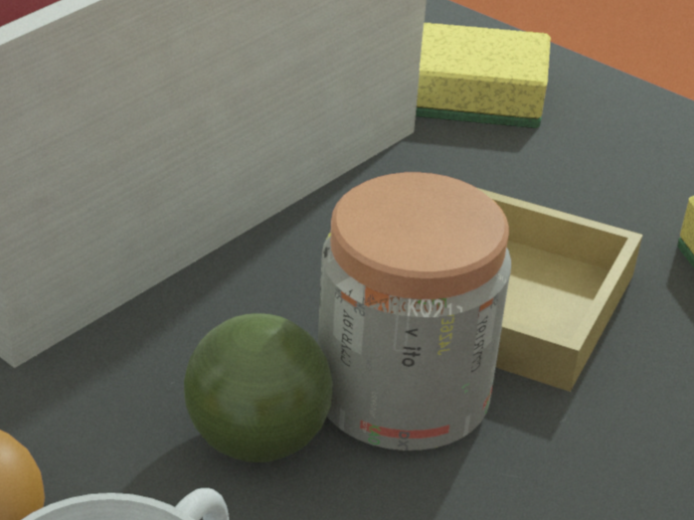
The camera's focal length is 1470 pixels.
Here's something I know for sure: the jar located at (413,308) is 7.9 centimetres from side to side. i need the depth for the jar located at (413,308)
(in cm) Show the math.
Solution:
True size = 7.9 cm, as given
Edges: (319, 307), (502, 315)
Size in the image = √((502 − 319)² + (315 − 307)²) = 183 px
Distance = focal length × true size / size in the image = 1470 × 7.9 / 183 = 63.5 cm
